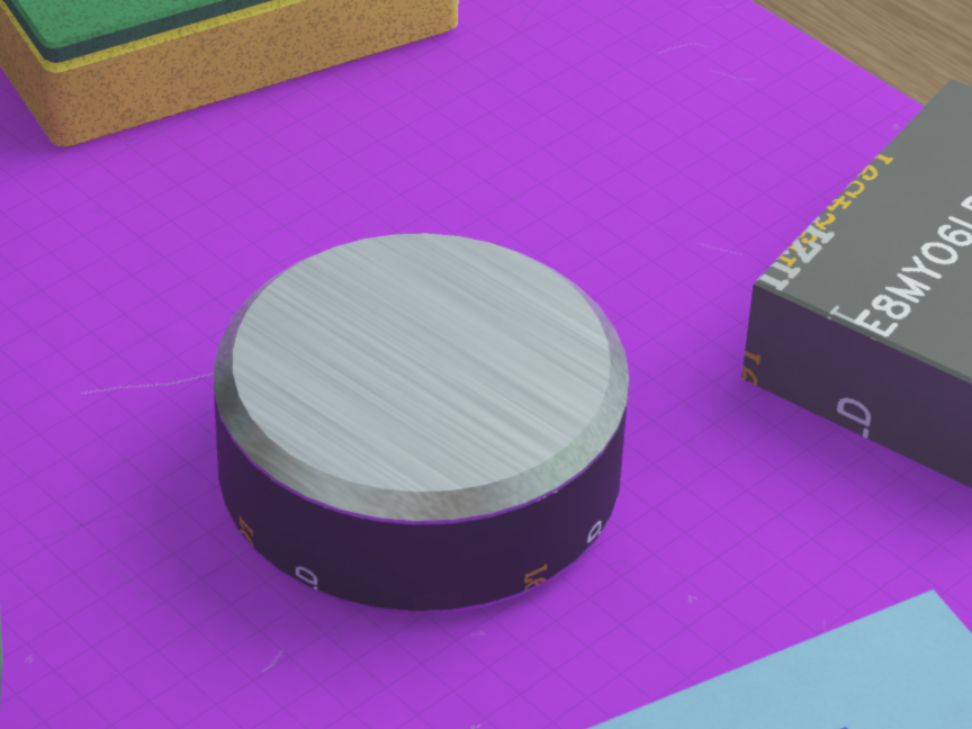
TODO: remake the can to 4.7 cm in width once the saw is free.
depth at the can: 56.1 cm
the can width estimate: 8.2 cm
